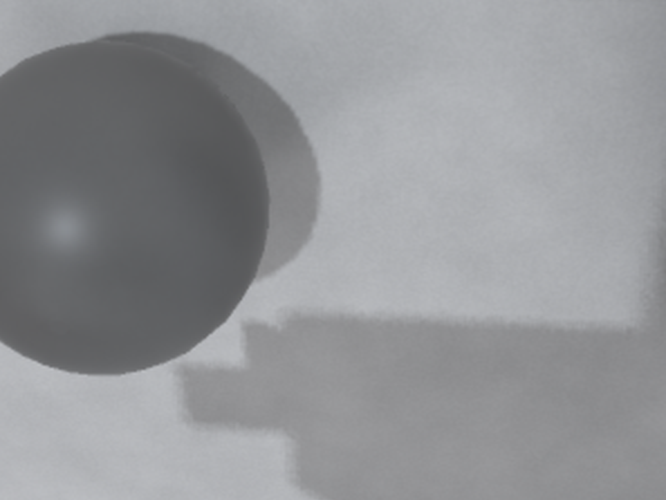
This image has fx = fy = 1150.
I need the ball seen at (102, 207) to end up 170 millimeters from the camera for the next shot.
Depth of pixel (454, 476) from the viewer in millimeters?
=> 278mm
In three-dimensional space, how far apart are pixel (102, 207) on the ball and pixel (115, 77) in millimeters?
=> 22mm
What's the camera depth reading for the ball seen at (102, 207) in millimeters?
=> 165mm
